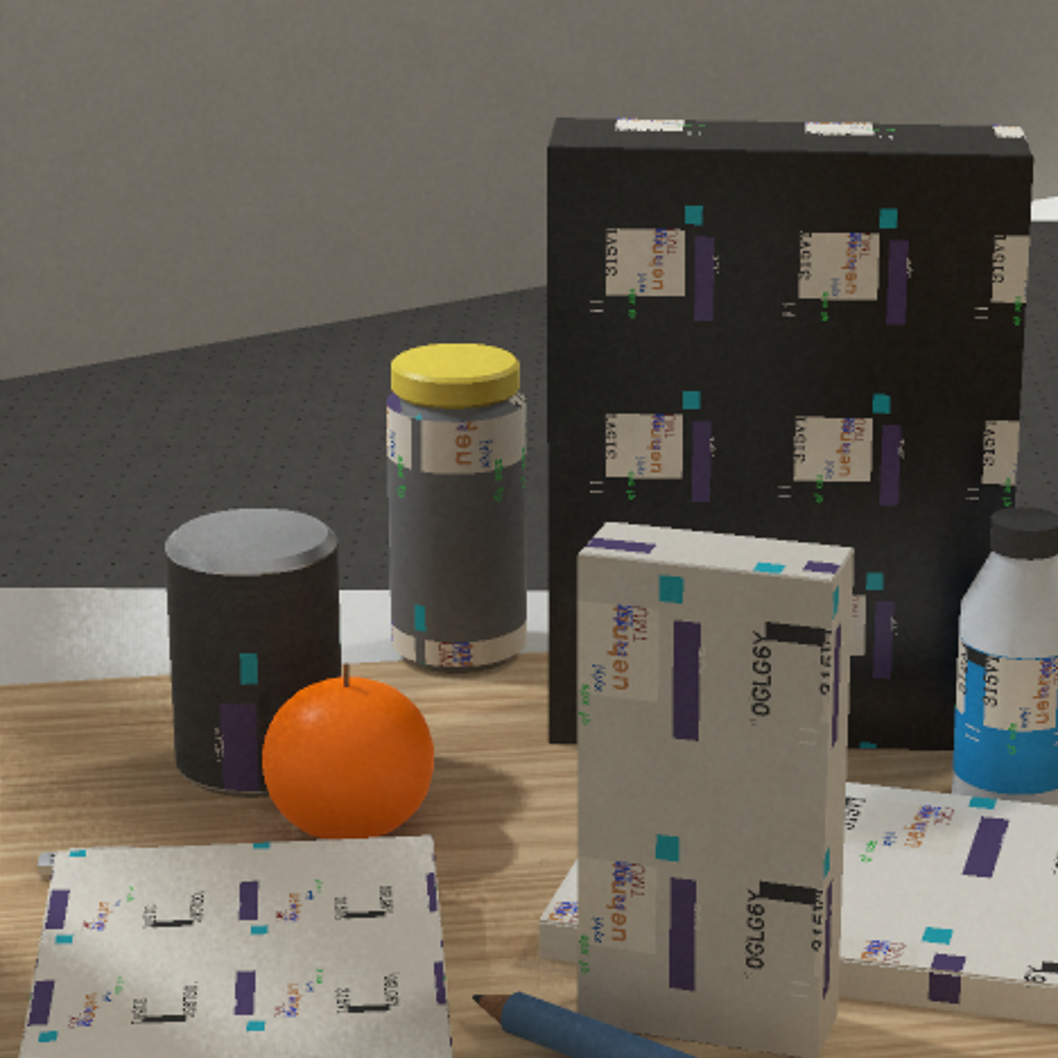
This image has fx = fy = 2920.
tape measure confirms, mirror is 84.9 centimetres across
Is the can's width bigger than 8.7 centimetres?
No
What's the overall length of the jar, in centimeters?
Roughly 15.6 centimetres
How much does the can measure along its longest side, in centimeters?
Roughly 12.6 centimetres
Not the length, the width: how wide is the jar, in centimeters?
Roughly 6.4 centimetres
